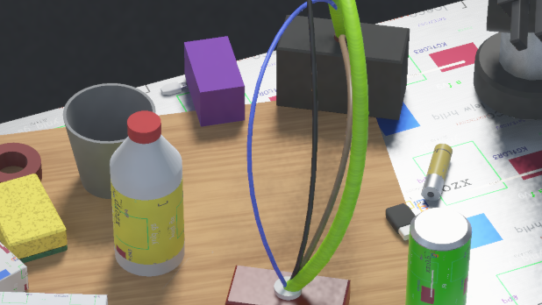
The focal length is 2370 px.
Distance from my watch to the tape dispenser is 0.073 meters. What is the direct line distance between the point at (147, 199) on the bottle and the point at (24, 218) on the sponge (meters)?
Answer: 0.14
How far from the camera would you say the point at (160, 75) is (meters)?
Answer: 2.76
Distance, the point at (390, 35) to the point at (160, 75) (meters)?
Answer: 0.51
